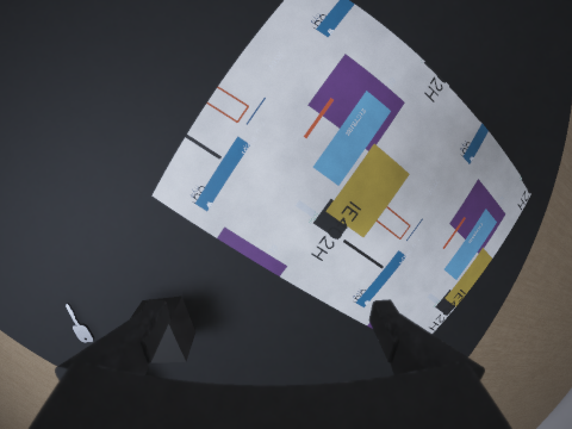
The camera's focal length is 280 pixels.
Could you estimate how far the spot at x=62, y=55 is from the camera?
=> ~16cm
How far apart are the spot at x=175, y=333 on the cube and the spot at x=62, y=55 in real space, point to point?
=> ~25.1cm
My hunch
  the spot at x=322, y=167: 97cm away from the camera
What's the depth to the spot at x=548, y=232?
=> ~107.6cm
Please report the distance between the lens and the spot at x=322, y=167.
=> ~20.3cm
